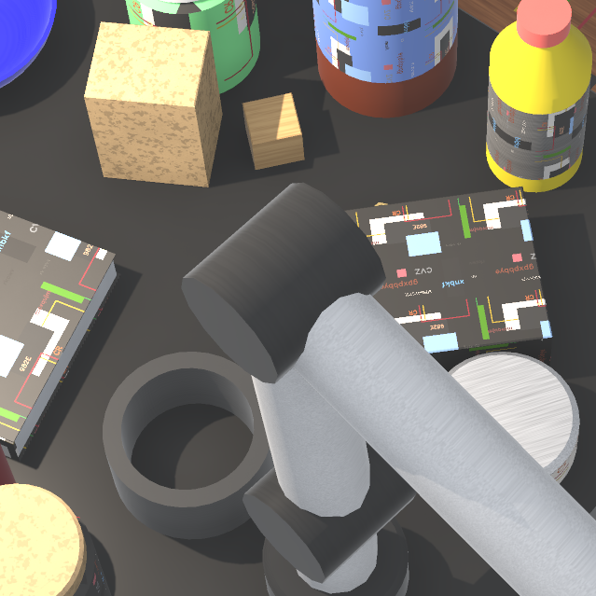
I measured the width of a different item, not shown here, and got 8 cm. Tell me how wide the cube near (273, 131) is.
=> Roughly 3 cm
